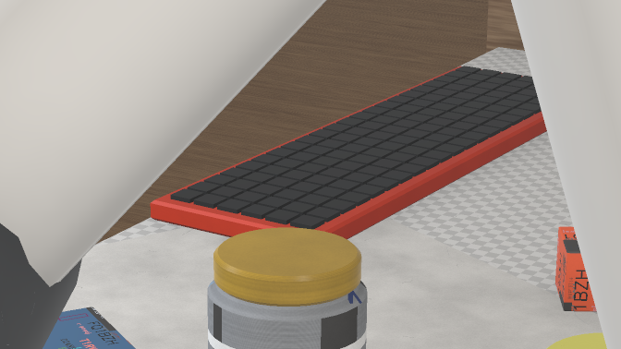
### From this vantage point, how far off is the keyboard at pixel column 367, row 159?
1.269 m

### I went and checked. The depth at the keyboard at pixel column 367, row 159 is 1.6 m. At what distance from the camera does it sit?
1.6 m

